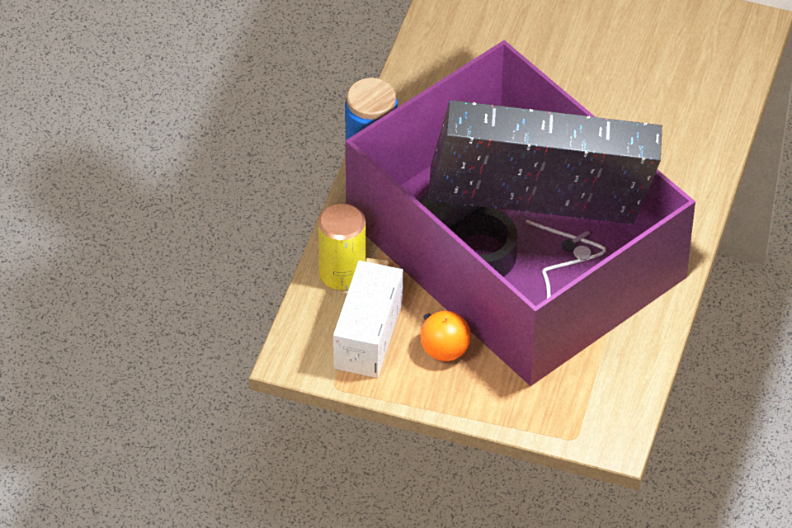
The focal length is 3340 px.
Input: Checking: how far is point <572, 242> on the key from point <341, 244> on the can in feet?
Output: About 1.2 feet.
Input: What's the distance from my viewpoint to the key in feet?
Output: About 15.7 feet.
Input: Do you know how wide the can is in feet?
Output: About 0.2 feet.
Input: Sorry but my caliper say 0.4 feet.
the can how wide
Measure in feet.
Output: 0.4 feet.
